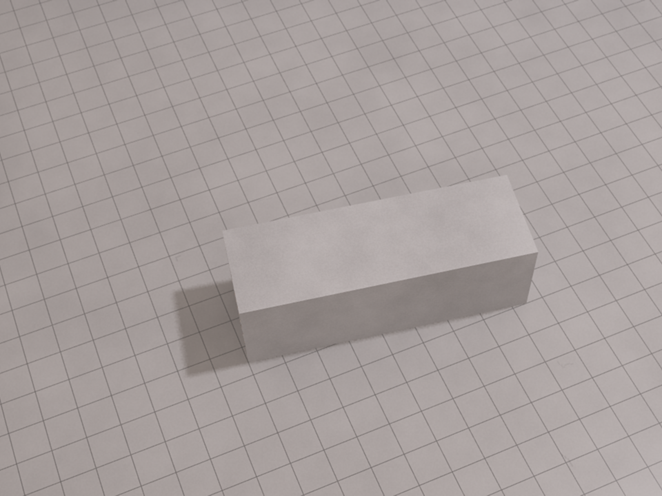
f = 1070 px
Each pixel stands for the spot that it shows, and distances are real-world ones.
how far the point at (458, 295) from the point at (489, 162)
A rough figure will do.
about 11 centimetres

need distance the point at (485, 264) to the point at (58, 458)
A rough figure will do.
about 22 centimetres

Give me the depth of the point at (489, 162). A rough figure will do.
about 60 centimetres

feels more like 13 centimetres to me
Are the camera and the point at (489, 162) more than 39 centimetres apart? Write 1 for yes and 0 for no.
1

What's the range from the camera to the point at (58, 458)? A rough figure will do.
about 51 centimetres

